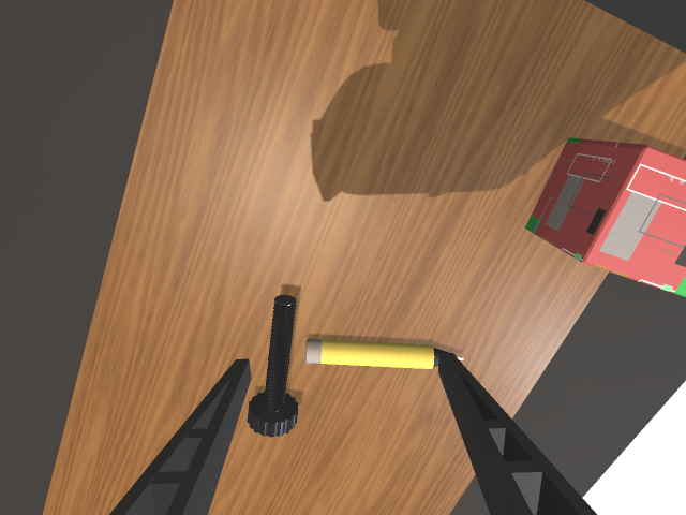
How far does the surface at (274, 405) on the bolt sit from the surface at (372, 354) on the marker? 2.4 in
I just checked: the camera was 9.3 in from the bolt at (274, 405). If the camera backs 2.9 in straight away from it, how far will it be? 12.2 in
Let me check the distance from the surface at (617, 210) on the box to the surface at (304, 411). 7.8 in
